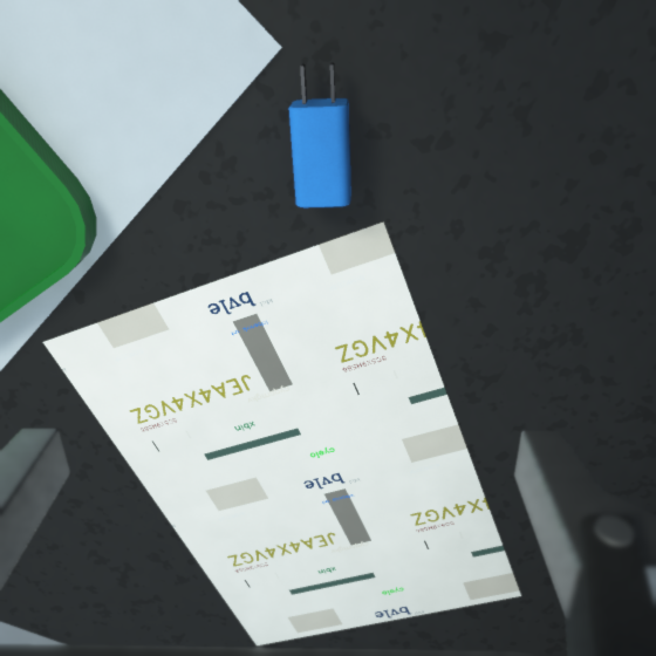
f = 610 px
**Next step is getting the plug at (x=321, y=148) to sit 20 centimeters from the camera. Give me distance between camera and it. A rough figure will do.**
around 27 centimeters

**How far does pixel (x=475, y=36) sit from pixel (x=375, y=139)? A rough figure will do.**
around 6 centimeters

